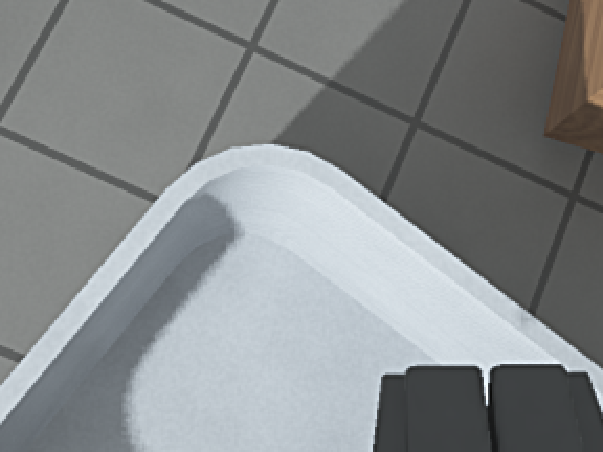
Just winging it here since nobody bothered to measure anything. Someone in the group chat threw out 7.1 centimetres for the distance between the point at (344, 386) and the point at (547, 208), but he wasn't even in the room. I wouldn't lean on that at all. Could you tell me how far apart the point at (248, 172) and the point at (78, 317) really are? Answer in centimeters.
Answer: About 3.2 centimetres apart.
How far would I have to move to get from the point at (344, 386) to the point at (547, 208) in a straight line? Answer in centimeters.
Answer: My estimate is 5.6 centimetres.
